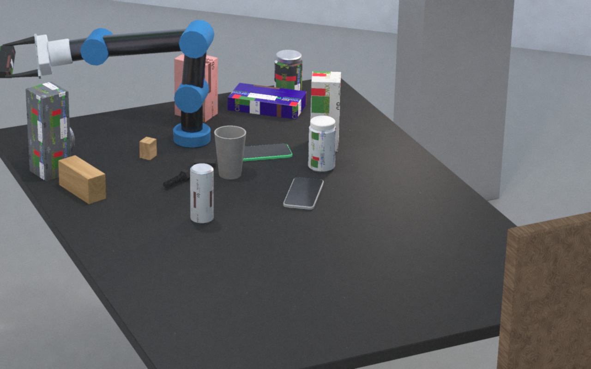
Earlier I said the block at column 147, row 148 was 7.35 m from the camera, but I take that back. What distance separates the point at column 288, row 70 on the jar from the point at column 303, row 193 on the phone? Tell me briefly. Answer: Approximately 0.58 m.
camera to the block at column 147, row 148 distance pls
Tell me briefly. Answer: 4.49 m.
